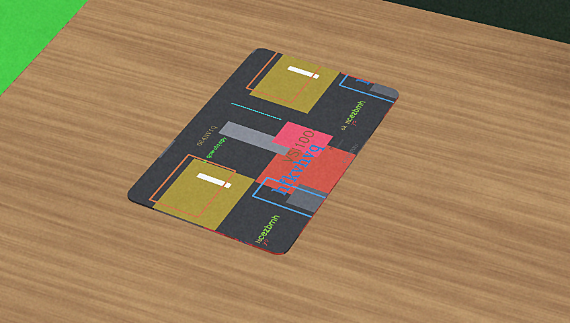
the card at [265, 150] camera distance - 41.4 centimetres
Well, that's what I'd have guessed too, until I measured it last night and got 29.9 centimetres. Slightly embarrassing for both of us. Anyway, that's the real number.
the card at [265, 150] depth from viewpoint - 29.9 centimetres
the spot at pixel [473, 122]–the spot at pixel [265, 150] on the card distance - 5 centimetres
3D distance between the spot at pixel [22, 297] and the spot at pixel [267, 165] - 6.3 centimetres
